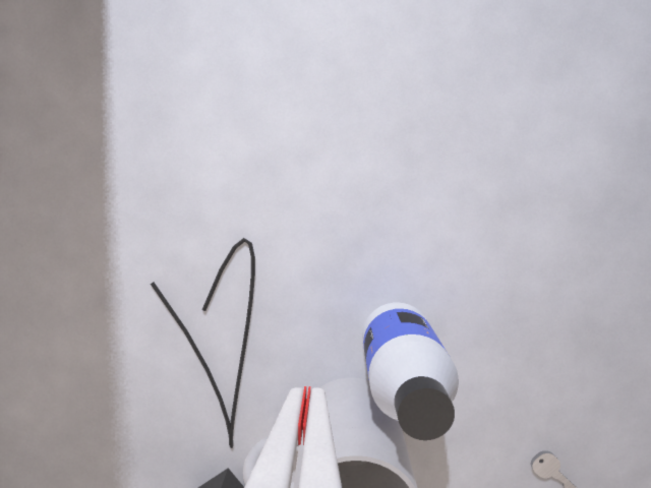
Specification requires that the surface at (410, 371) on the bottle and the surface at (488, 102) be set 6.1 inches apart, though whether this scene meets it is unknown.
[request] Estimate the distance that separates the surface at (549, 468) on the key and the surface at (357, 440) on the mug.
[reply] 7.6 inches
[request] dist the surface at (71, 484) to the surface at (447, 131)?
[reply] 16.6 inches
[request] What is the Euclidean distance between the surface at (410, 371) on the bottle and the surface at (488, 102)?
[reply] 7.7 inches
